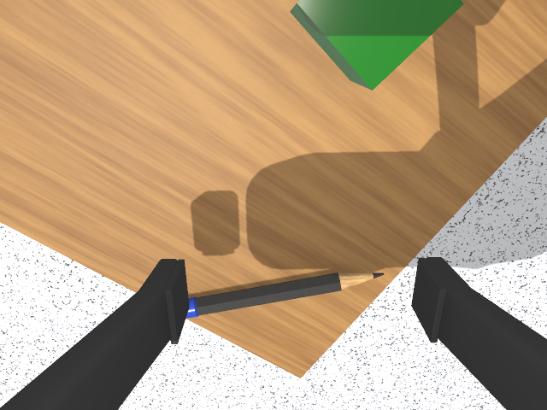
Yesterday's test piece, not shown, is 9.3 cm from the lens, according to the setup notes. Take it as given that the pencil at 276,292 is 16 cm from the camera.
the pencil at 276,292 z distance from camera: 16 cm
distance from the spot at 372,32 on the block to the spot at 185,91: 6.6 cm
